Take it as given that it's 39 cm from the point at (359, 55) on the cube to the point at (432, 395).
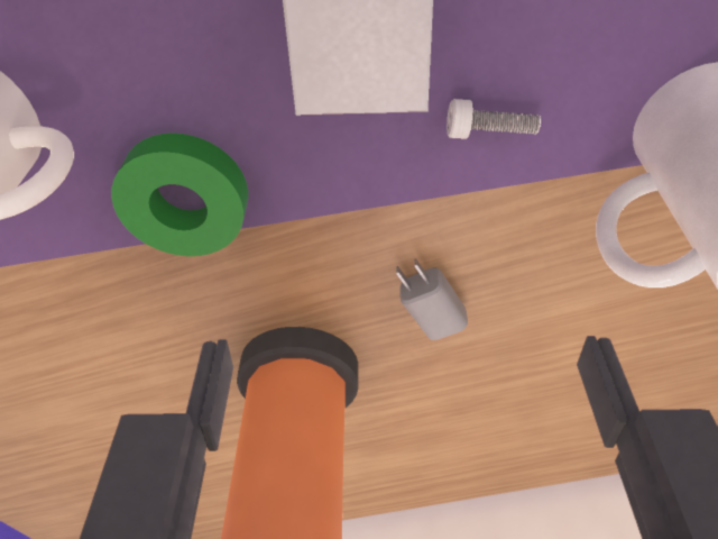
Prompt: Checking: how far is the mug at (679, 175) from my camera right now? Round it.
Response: 34 cm.

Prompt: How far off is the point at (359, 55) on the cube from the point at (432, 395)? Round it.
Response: 39 cm.

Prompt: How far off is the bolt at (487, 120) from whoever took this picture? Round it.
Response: 37 cm.

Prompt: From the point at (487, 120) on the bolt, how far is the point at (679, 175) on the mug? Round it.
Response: 11 cm.

